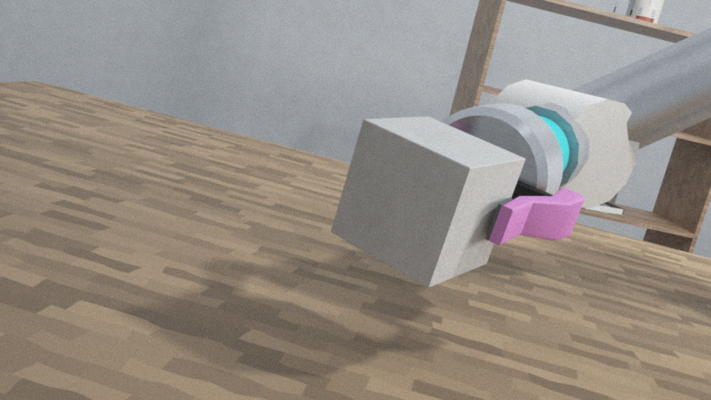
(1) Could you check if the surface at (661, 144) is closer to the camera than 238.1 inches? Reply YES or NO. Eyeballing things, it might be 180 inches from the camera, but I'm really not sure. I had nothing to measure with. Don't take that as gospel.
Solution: YES.
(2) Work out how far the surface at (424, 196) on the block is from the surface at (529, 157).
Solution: Roughly 4.2 inches.
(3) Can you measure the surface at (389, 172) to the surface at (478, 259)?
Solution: Roughly 2.7 inches.
